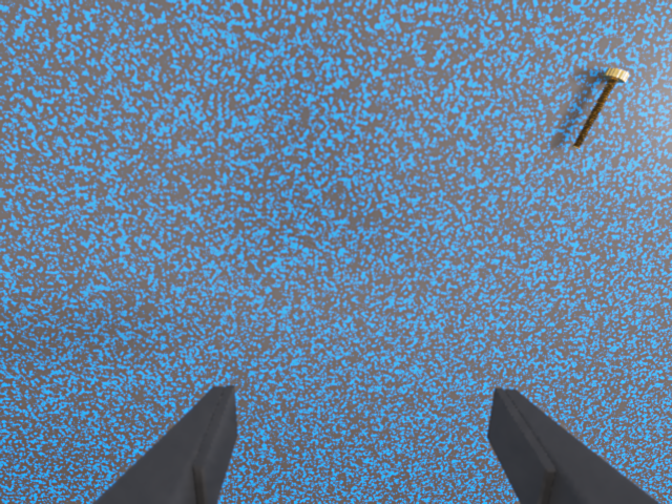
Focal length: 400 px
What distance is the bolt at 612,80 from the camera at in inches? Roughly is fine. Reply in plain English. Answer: Relative to the camera, the bolt at 612,80 sits at a depth of 5 inches.
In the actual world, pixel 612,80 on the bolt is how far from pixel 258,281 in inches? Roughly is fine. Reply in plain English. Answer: Pixel 612,80 on the bolt and pixel 258,281 are 6 inches apart.
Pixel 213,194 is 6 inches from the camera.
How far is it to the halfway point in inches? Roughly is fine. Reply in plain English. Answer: It works out to 3 inches.
